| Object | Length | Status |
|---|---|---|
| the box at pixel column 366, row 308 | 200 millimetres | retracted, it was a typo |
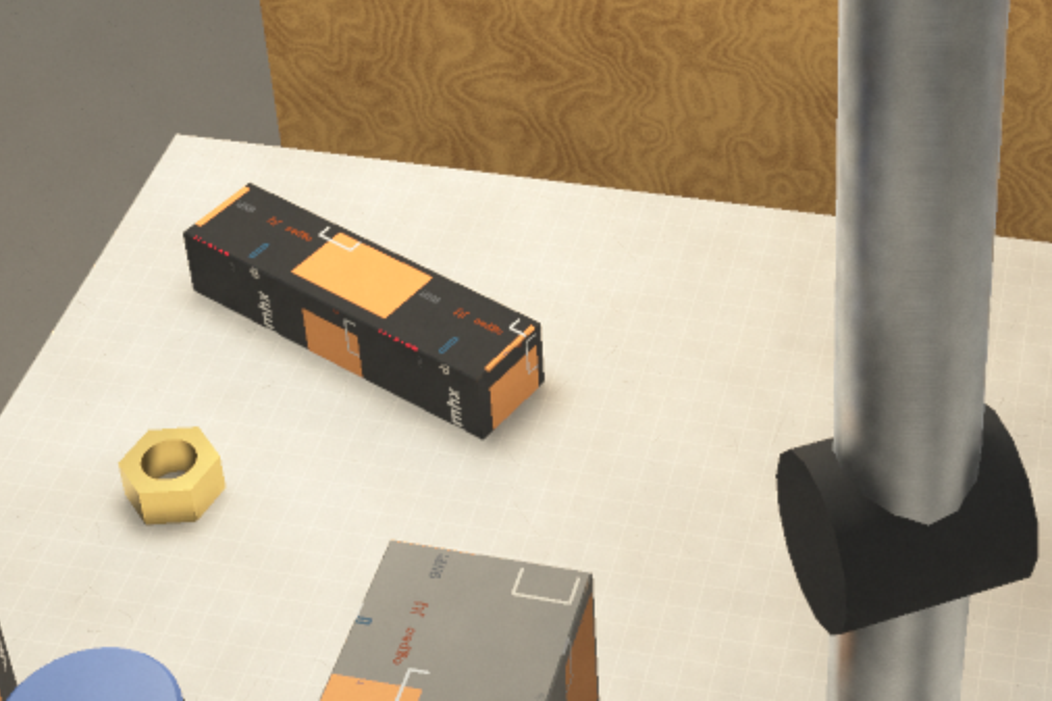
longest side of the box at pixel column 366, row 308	189 millimetres
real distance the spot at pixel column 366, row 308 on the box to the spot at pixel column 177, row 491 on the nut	121 millimetres
